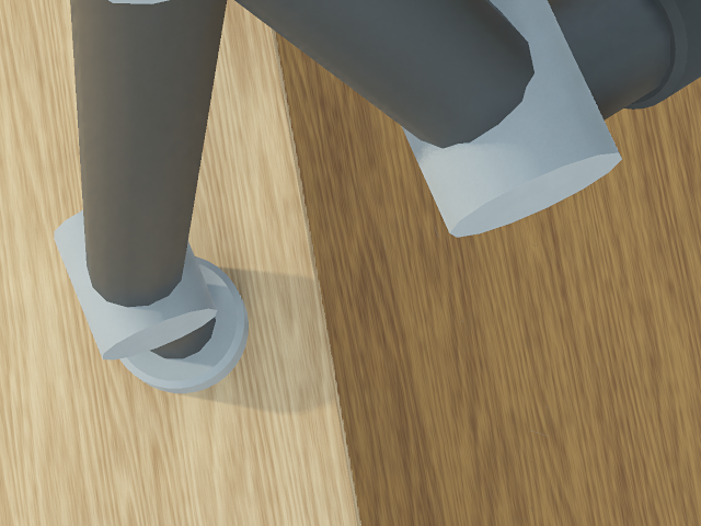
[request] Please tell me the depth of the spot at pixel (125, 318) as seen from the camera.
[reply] around 800 mm
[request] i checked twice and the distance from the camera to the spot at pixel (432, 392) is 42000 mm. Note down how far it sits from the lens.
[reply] About 1694 mm, going by the photo. Is 42000 mm a typo?
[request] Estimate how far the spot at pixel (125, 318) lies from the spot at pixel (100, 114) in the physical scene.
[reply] around 261 mm
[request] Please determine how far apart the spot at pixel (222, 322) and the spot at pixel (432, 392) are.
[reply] around 738 mm
